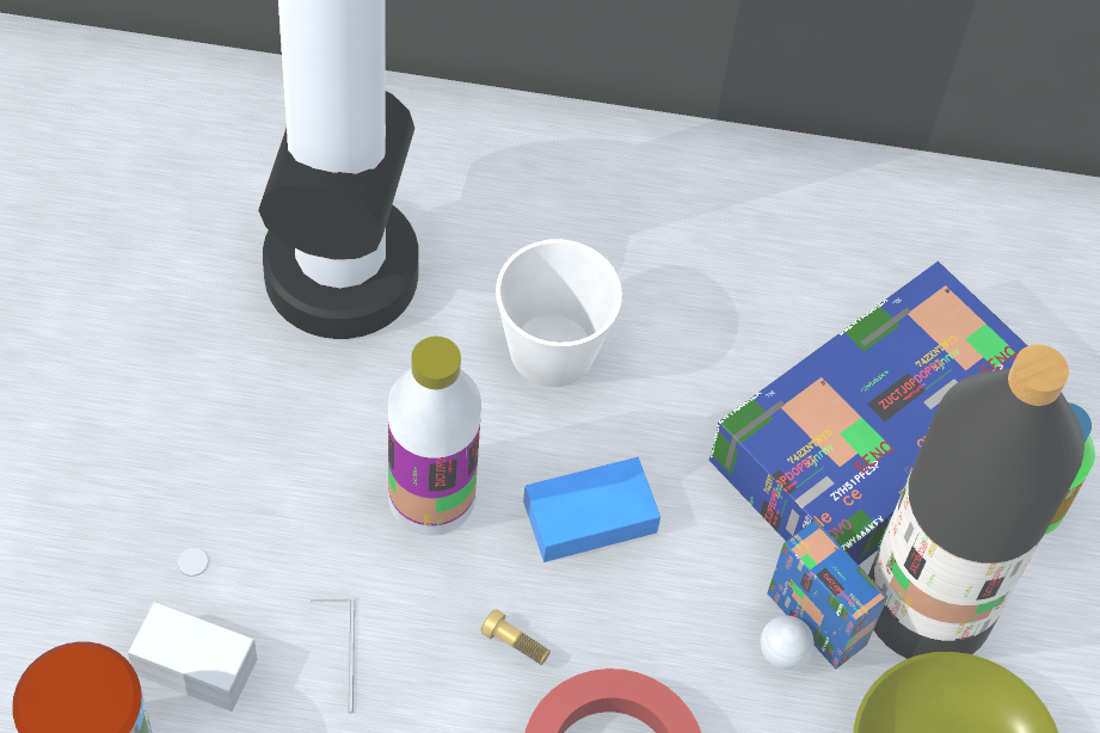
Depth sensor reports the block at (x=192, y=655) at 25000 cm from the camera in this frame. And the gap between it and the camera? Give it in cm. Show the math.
25000 cm can't be right, so I'll go by the picture.
True size ≈ 4.6 cm
Edges: (179, 690), (206, 621)
Apparent size = √((206 − 179)² + (690 − 621)²) = 74 px
Focal length ≈ 2230 px
Depth = focal length × true size ÷ apparent size = 2230 × 4.6 ÷ 74 = 138.6 cm
